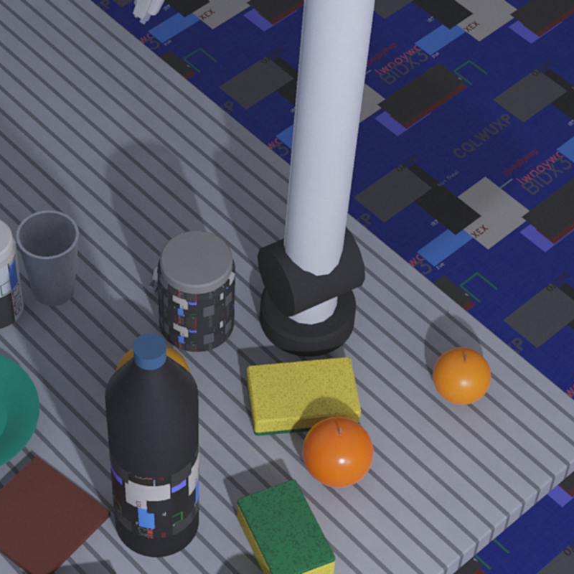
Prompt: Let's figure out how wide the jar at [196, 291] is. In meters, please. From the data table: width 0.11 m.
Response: The width of the jar at [196, 291] is 0.11 m.

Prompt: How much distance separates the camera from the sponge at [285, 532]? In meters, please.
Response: The depth at the sponge at [285, 532] is 2.4 m.

